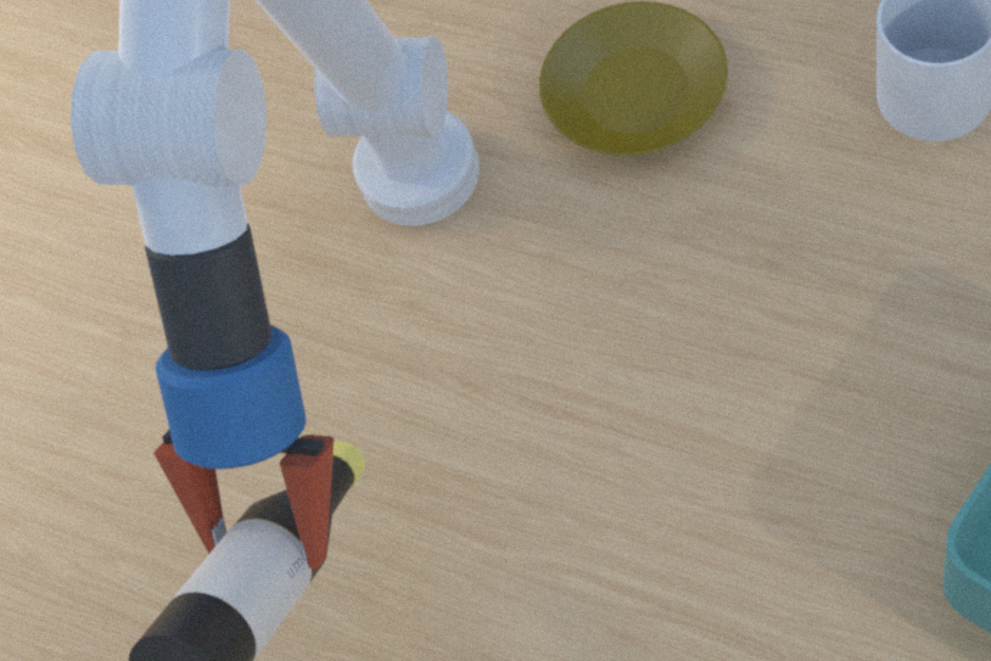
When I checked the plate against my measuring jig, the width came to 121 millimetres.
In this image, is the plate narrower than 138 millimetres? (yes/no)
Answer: Yes.
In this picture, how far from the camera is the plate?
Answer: The distance between the lens and the plate is 1086 millimetres.
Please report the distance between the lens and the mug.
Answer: The scene depth at the mug is 1050 millimetres.
